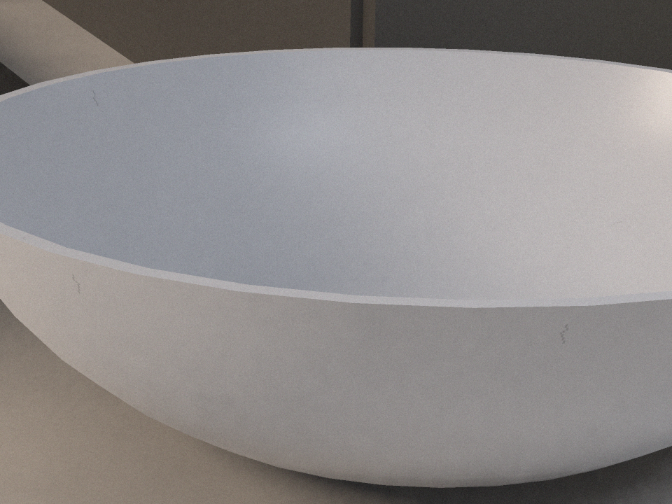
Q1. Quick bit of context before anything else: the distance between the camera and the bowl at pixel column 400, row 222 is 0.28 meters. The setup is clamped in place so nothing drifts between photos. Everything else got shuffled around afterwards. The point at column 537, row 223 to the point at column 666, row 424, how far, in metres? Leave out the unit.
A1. 0.096

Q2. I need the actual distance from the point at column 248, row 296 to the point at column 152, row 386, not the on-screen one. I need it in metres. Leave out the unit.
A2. 0.026

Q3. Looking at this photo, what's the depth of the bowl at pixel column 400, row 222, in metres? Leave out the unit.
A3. 0.28

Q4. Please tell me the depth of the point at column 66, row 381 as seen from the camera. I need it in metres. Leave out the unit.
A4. 0.24

